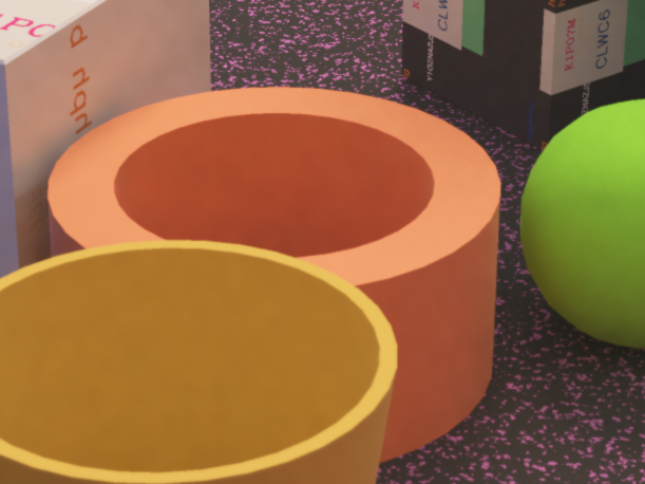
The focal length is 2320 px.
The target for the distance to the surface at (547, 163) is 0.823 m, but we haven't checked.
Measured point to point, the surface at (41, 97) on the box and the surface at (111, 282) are 0.131 m apart.
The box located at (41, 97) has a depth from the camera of 0.555 m.
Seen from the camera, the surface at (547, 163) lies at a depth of 0.56 m.
